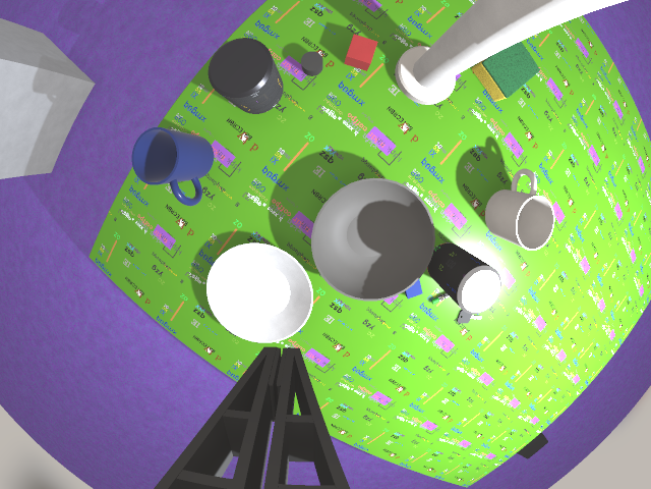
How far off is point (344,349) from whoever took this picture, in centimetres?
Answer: 48
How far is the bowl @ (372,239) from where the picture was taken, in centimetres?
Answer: 43
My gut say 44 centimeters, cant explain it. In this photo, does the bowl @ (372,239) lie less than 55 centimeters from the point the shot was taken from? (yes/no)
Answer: Yes
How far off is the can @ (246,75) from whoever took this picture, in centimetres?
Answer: 27
